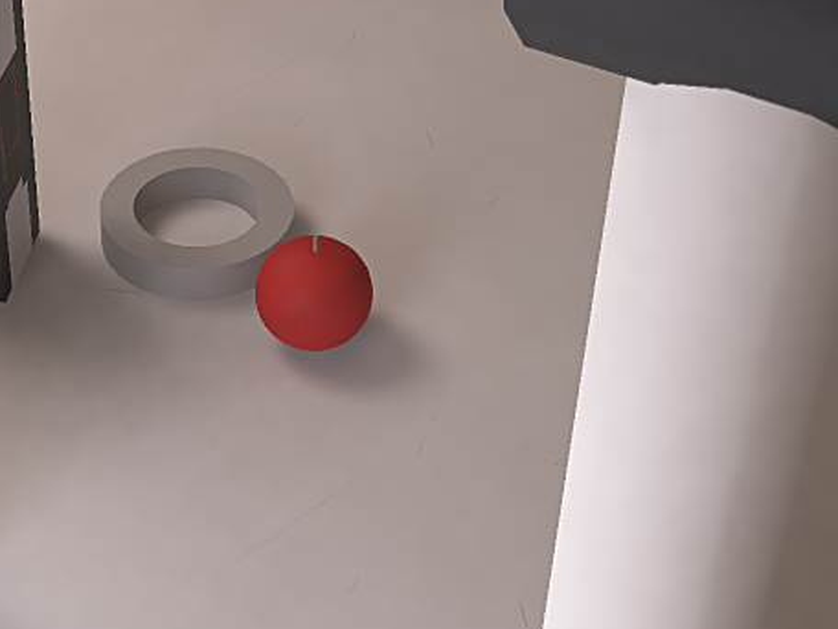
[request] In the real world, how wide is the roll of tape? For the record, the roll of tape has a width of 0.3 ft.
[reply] 0.3 ft
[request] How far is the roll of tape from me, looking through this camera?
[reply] 3.5 ft
